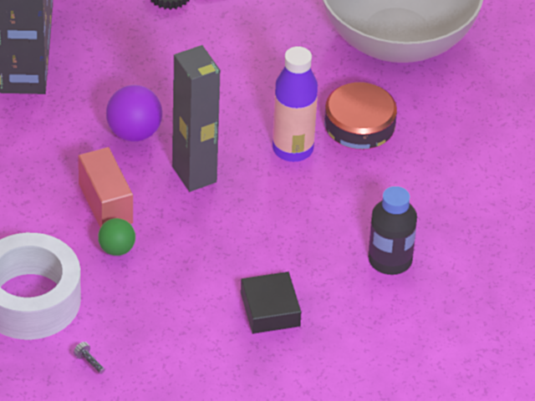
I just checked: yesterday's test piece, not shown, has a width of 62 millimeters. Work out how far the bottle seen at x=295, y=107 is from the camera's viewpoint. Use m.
About 3.18 m from the camera.
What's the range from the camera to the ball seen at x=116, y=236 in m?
Roughly 3.1 m.
